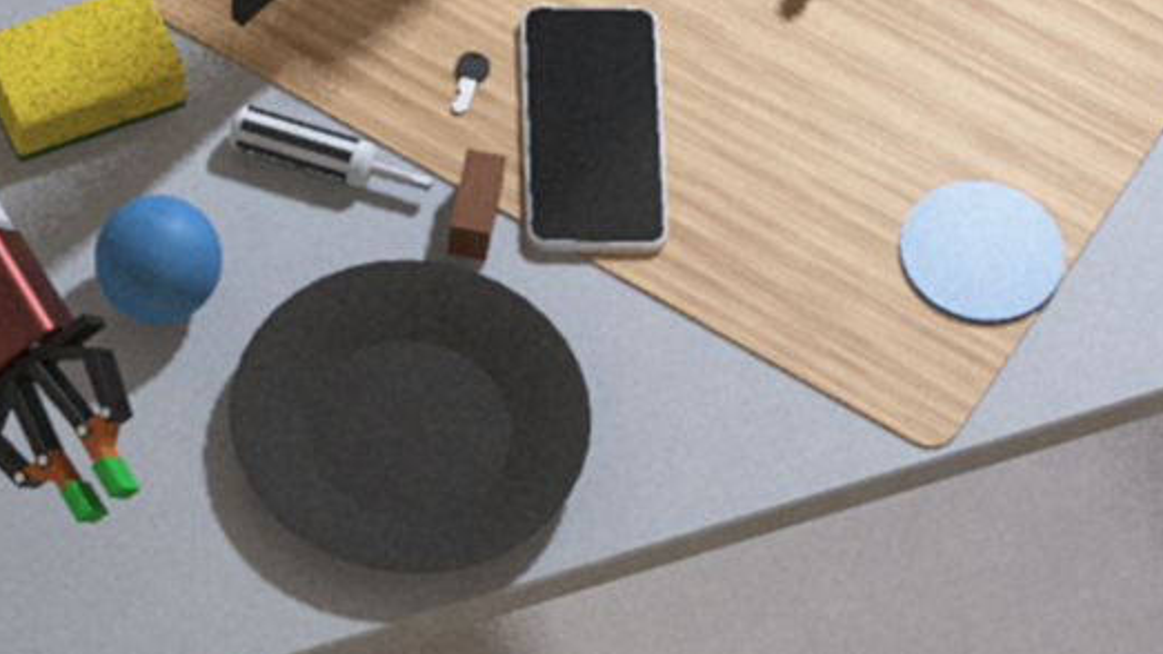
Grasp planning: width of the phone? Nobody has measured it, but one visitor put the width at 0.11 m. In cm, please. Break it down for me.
Depth ~ 238.1 cm
Endpoints: (523, 132), (661, 128)
Span in the image = sqrt((661 - 523)**2 + (132 - 128)**2) = 138 px
Focal length ~ 4470 px
Actual span = depth * span in the image / focal length = 238.1 * 138 / 4470 = 7.4 cm
